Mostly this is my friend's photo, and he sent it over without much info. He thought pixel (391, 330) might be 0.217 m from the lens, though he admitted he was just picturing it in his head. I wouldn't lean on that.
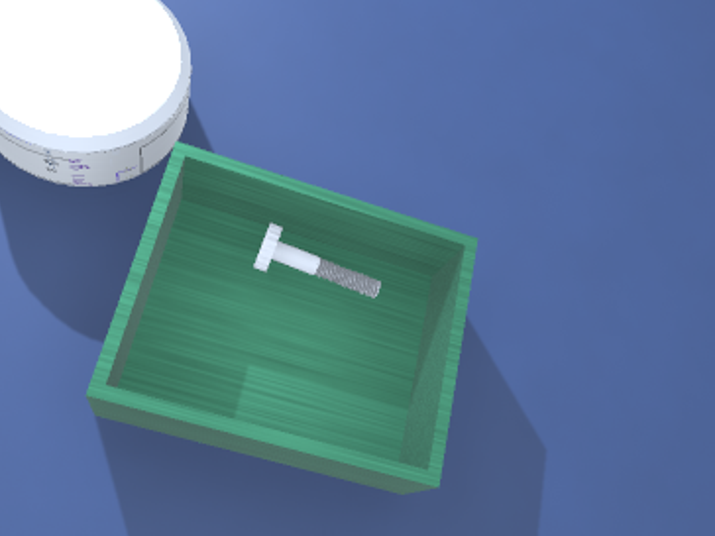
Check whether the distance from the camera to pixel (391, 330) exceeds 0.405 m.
No
